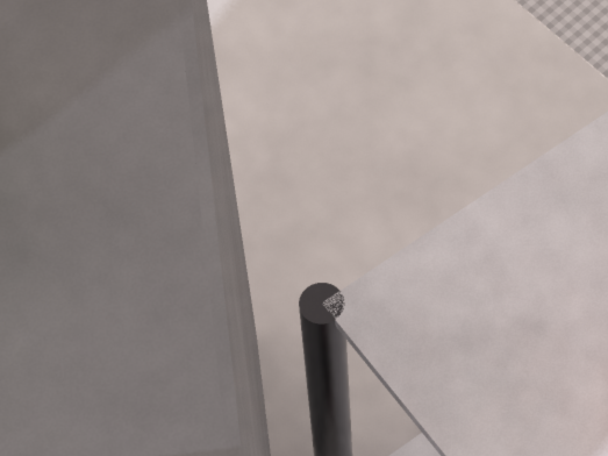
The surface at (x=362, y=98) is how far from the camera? 1.29 meters
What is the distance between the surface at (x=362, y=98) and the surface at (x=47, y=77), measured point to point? 0.705 meters
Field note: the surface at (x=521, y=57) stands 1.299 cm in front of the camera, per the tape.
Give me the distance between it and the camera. Roughly 1.299 meters. The 1.299 cm figure must have the wrong number or unit.
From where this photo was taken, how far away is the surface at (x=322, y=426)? 1.042 meters
